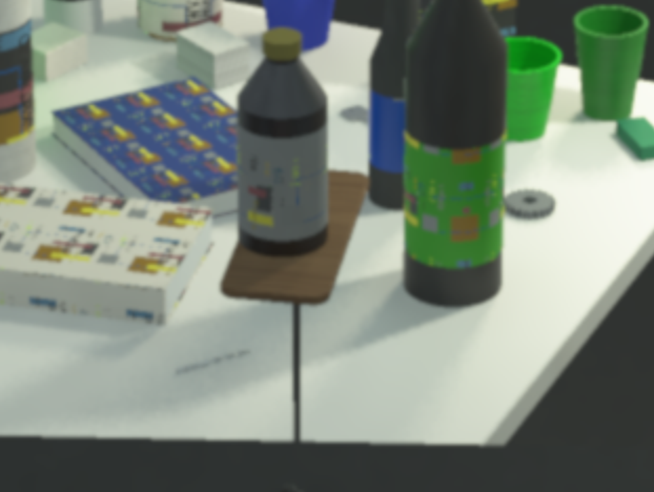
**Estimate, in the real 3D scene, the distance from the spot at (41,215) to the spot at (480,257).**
Somewhere around 0.4m.

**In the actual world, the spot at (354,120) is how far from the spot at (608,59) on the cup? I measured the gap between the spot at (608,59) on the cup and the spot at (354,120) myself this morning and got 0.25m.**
No need to estimate: it's 0.25m.

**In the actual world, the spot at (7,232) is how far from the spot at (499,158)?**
Straight line: 0.44m.

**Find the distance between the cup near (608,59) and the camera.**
That's 3.46m.

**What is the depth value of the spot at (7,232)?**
Depth: 3.22m.

